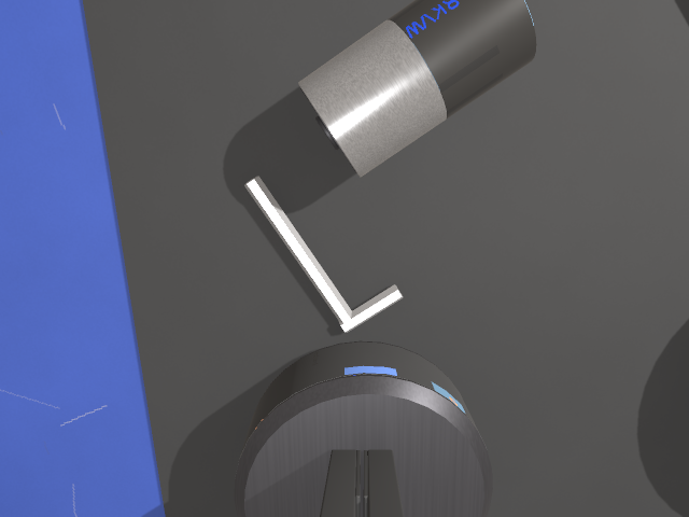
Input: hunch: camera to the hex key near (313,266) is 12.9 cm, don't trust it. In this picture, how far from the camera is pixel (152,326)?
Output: 17.8 cm.
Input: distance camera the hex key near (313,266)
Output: 16.8 cm.
